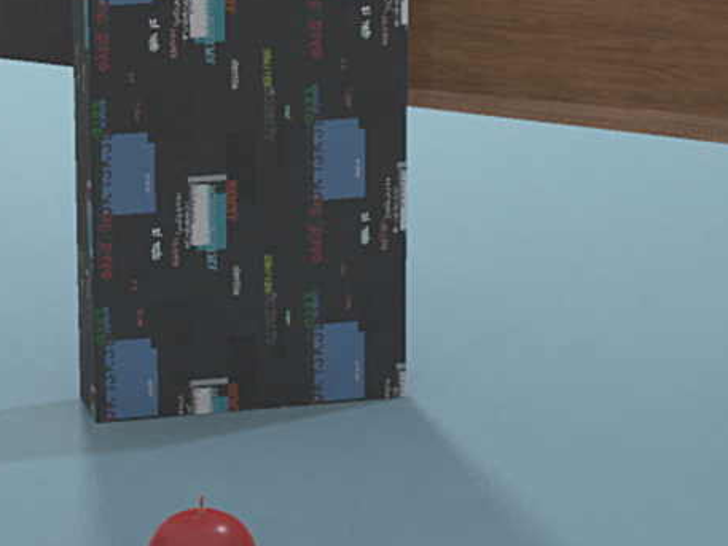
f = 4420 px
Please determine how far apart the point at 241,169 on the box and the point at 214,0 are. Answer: 0.11 m
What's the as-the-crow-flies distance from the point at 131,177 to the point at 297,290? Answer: 0.13 m
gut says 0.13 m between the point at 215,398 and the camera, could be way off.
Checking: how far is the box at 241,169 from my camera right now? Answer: 2.74 m
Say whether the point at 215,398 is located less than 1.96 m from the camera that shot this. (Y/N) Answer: N
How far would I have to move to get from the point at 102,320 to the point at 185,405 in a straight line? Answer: 0.08 m
